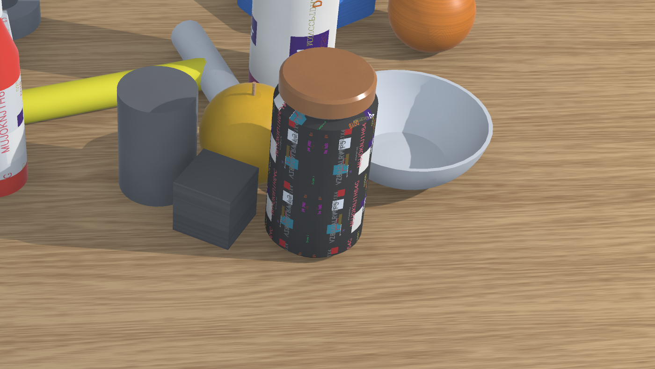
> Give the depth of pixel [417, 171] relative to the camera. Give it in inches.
36.1 in.
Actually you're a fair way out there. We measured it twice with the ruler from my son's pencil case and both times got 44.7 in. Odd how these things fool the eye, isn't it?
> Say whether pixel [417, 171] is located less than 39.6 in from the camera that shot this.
No.
